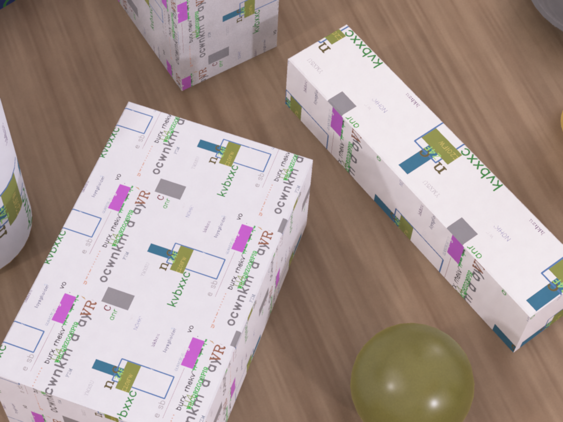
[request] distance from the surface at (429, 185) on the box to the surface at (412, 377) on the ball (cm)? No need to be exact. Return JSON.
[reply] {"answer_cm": 11}
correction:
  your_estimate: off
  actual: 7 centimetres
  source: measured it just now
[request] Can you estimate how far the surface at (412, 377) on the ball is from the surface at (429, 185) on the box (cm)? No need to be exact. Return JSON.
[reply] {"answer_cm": 7}
